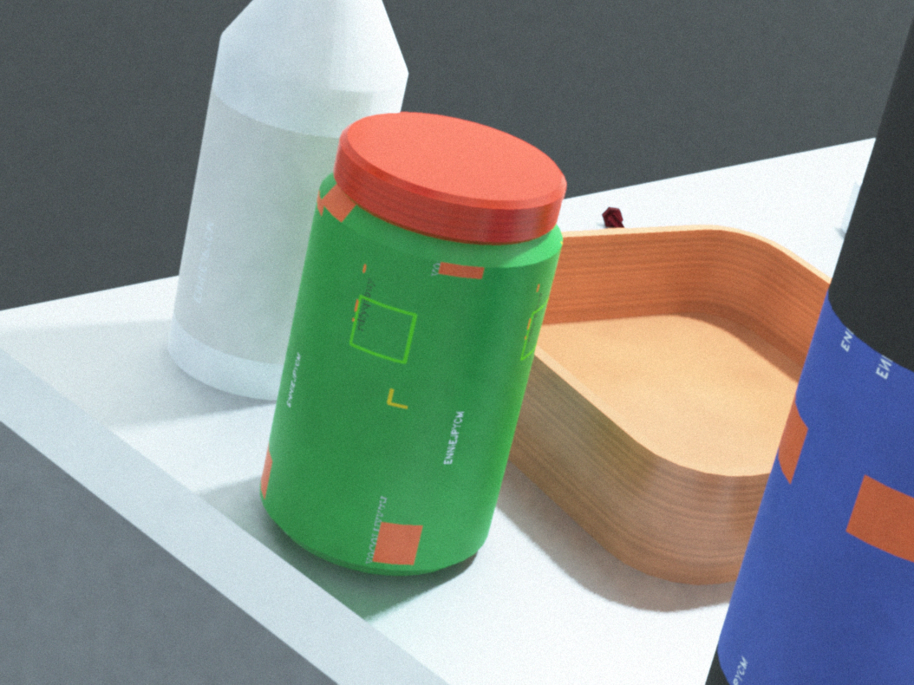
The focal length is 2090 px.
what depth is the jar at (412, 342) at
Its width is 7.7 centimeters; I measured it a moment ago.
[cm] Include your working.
Real size ≈ 7.7 cm, as given
Opposite edges: (292, 321), (530, 369)
Apparent size = √((530 − 292)² + (369 − 321)²) = 243 px
Depth = focal length × real size ÷ apparent size = 2090 × 7.7 ÷ 243 = 66.2 cm
